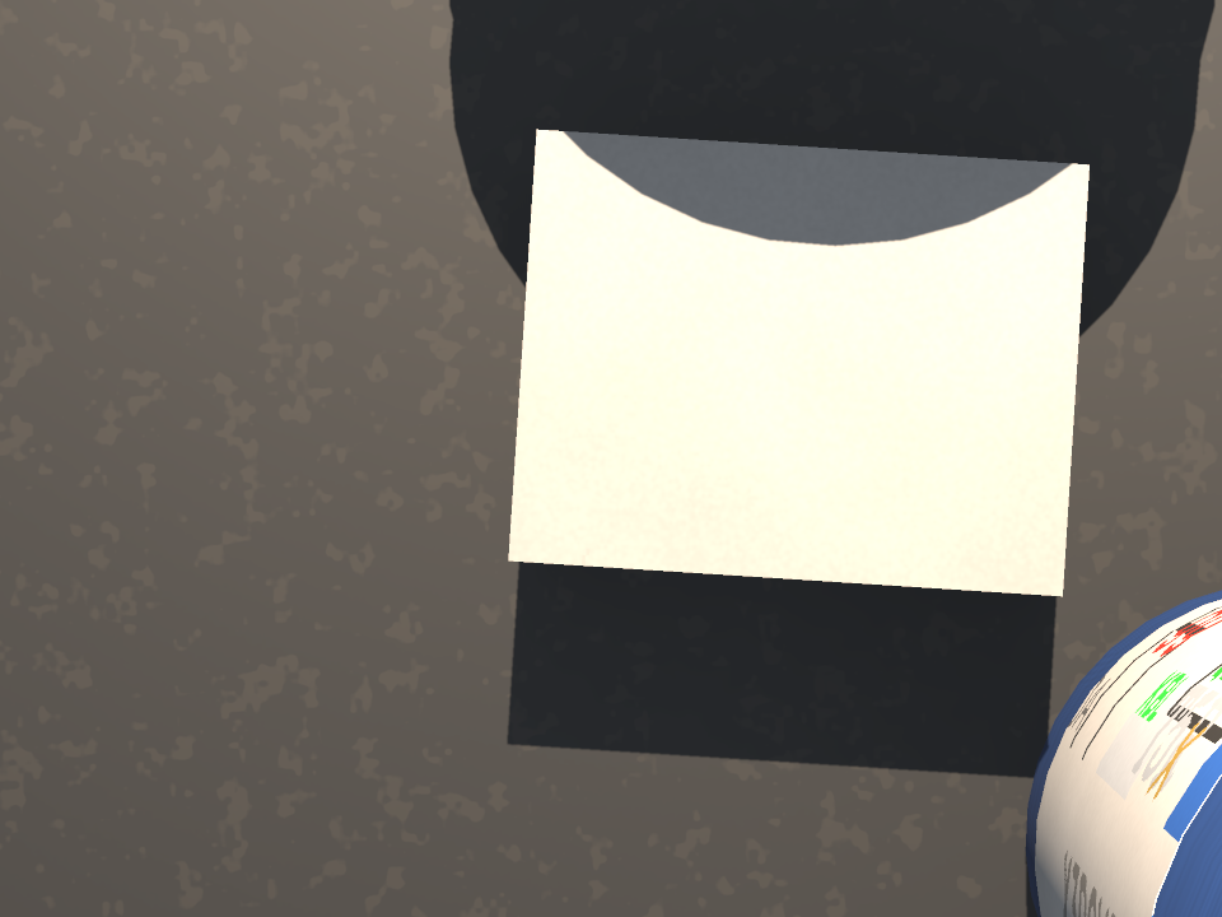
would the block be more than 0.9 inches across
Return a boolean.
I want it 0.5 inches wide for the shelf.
True

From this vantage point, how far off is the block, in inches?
~11.9 inches

